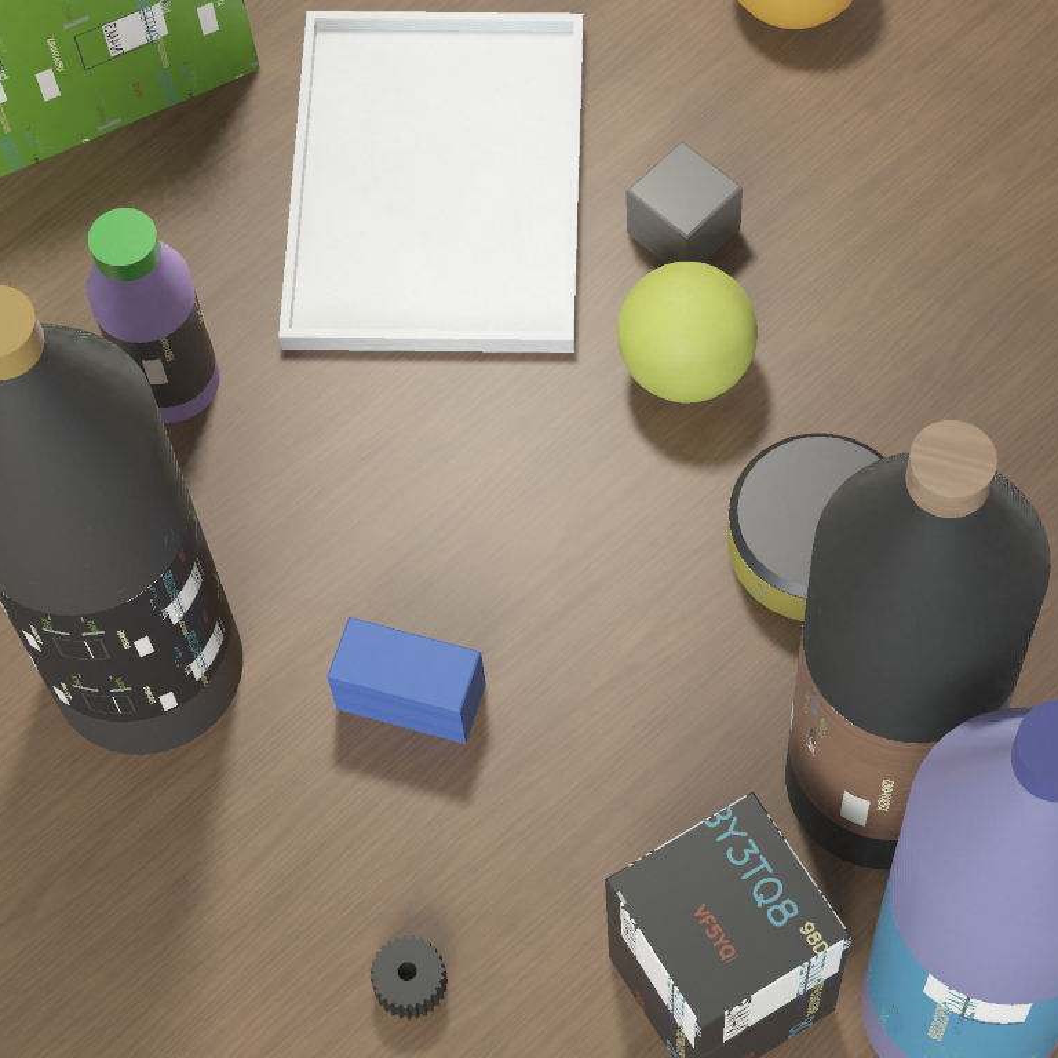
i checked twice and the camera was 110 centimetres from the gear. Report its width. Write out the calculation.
Depth ~ 110.0 cm (your figure)
Edge pixels: (372, 986), (444, 968)
Apparent span = sqrt((444 - 372)**2 + (986 - 968)**2) = 74 px
Focal length ~ 2620 px
Real span = depth * apparent span / focal length = 110.0 * 74 / 2620 = 3.1 cm
